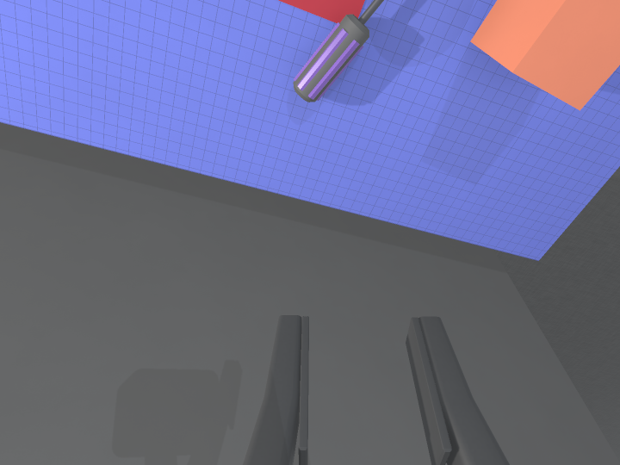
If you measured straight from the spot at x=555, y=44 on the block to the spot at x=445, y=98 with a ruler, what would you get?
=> Approximately 9.9cm.
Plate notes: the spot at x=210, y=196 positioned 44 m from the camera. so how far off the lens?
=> Roughly 43.5cm. The 44 m figure must have the wrong number or unit.
